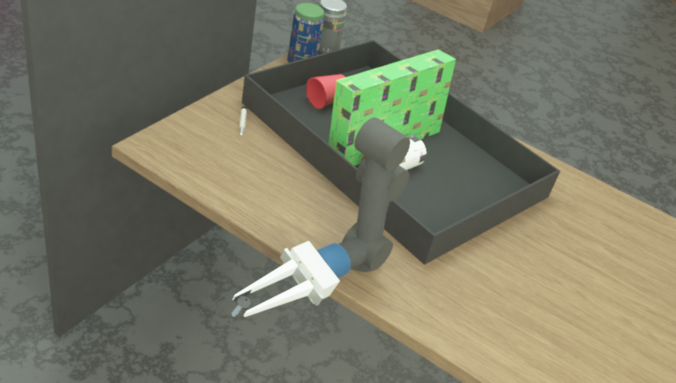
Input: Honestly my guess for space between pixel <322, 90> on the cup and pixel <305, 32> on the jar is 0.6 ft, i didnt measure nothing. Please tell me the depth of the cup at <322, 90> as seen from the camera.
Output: roughly 5.8 ft
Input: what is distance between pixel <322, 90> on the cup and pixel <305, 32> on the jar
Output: roughly 0.5 ft
